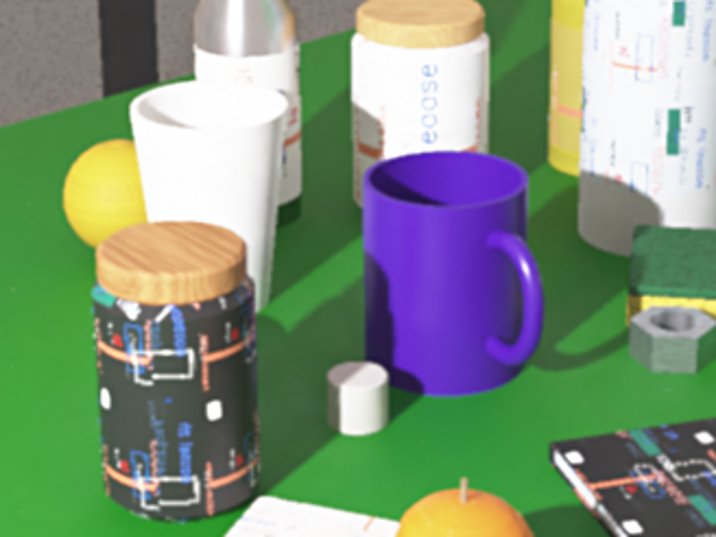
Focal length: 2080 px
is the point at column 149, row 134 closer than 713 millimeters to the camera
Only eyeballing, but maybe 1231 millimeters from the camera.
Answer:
No
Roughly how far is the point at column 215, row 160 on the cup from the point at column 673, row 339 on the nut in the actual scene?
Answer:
253 millimeters
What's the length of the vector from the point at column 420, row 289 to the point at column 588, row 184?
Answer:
225 millimeters
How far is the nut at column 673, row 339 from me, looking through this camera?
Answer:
1061 millimeters
